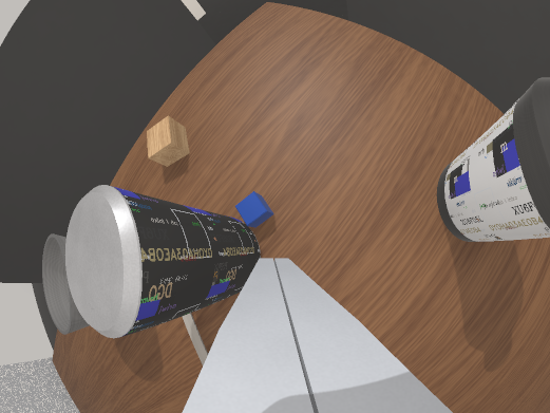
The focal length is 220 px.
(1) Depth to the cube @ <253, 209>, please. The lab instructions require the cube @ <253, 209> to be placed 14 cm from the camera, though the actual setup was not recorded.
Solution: Around 16 cm
